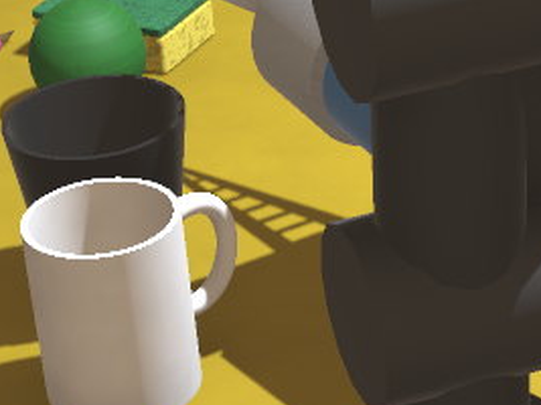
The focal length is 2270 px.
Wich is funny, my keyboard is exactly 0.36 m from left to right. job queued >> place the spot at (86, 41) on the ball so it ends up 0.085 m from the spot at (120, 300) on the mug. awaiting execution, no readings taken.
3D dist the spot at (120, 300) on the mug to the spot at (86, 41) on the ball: 0.296 m
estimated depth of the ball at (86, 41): 1.239 m
